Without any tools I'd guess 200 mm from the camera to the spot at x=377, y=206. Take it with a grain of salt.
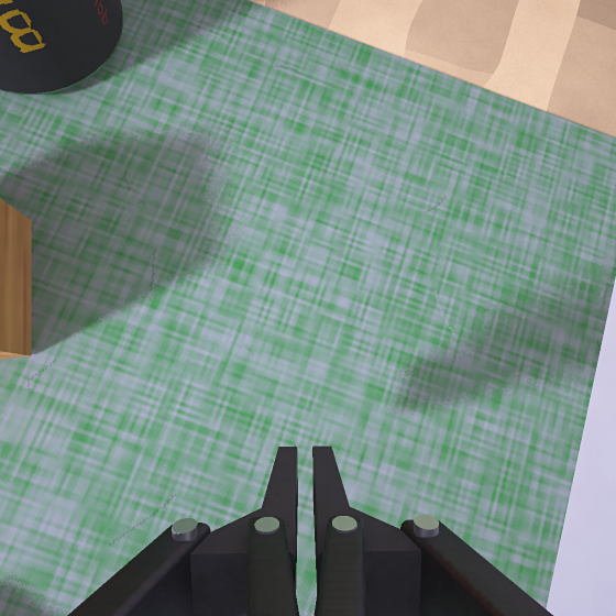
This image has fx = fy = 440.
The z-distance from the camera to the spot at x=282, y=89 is 179 mm.
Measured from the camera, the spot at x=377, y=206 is 174 mm away.
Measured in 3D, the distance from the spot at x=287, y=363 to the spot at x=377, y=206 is 70 mm.
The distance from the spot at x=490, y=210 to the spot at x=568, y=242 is 34 mm.
